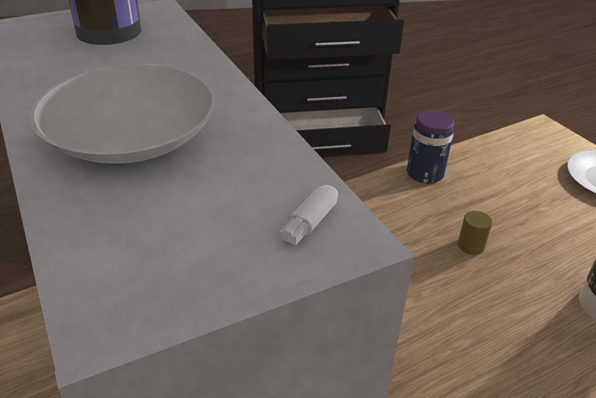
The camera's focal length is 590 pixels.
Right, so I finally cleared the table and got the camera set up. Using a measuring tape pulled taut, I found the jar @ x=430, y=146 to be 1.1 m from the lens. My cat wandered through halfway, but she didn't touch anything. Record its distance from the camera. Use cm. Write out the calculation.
Distance = 110.0 cm (as stated)
There's nothing to calculate: the depth is 110.0 cm.
